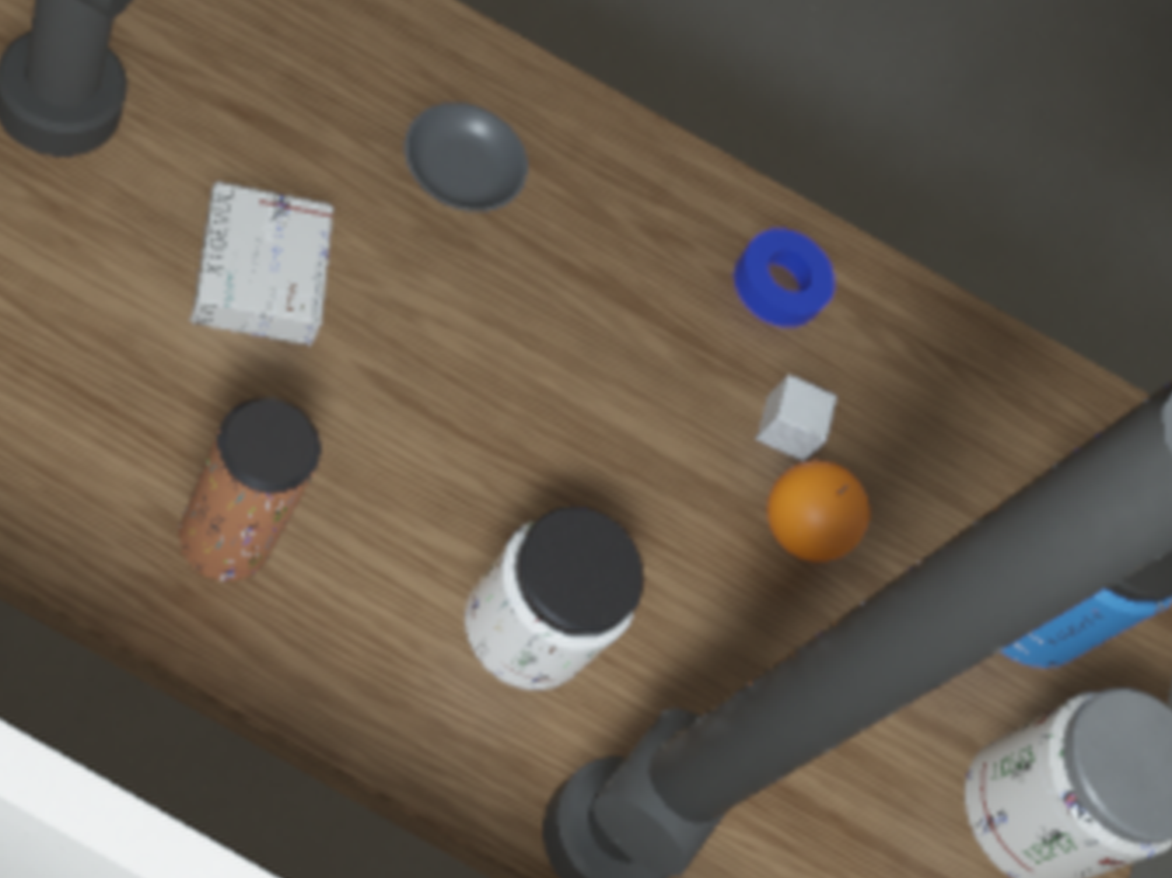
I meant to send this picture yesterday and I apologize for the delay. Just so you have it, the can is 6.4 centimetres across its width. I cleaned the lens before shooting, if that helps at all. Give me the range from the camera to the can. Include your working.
Actual span ~ 6.4 cm (as stated)
Edge pixels: (204, 470), (291, 508)
Span in the image = sqrt((291 - 204)**2 + (508 - 470)**2) = 95 px
Focal length ~ 1800 px
Distance = focal length * actual span / span in the image = 1800 * 6.4 / 95 = 121.3 cm
